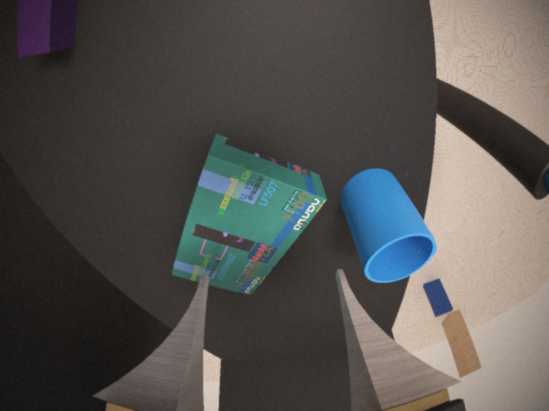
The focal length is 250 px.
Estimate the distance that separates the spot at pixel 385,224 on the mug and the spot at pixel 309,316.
The vector from the spot at pixel 385,224 on the mug to the spot at pixel 309,316 has a length of 328 mm.

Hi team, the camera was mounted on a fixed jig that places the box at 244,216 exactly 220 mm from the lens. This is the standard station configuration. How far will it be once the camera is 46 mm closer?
Going by the figure you gave, it's 174 mm.

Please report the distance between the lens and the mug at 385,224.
Seen from the camera, the mug at 385,224 lies at a depth of 186 mm.

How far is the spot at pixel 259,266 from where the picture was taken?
Measured from the camera, the spot at pixel 259,266 is 270 mm away.

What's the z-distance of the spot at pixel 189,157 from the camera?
The spot at pixel 189,157 is at a depth of 224 mm.

